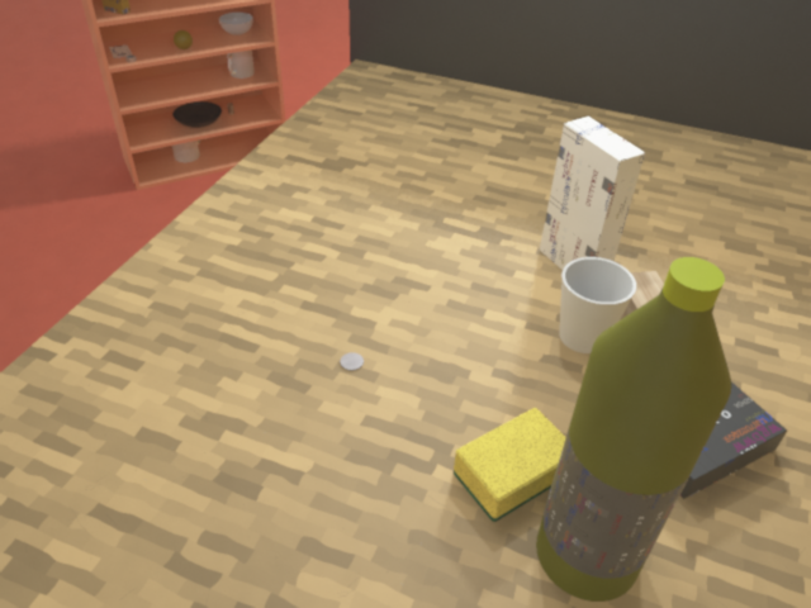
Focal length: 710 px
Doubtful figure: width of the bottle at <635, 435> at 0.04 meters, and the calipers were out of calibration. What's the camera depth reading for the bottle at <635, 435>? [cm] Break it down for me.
Physical span ≈ 8.4 cm
Edge pixels: (578, 396), (698, 458)
Span in pixels = √((698 - 578)² + (458 - 396)²) = 135 px
Distance from the camera = focal length · physical span / span in pixels = 710 · 8.4 / 135 = 44.2 cm
